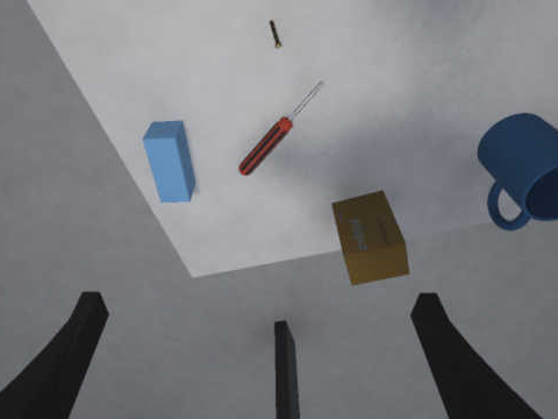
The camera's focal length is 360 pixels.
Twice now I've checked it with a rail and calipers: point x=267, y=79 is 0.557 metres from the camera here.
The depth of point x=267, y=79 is 0.557 metres.
